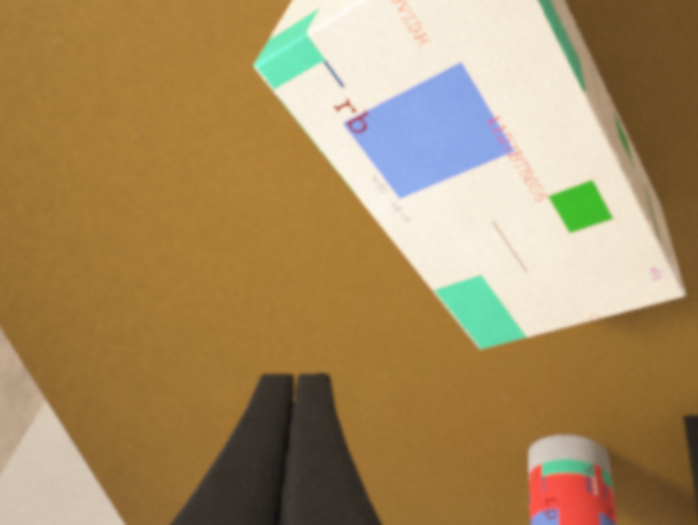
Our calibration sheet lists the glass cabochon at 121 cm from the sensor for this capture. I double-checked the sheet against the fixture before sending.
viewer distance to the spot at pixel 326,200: 27 cm
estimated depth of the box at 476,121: 18 cm
